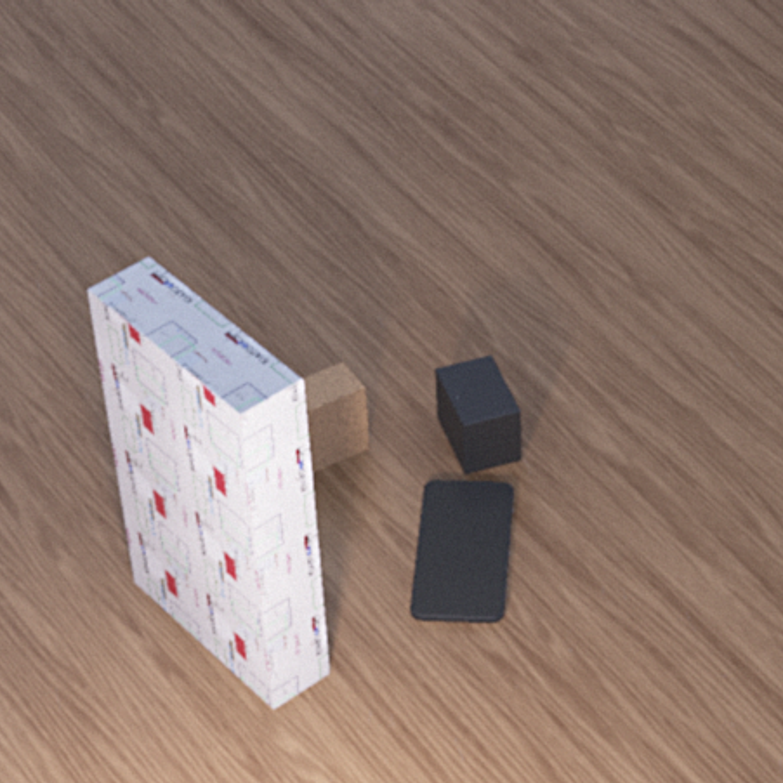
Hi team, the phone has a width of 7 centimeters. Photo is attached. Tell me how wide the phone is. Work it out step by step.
True size ~ 7.0 cm (from the question)
So the width is 7.0 cm.
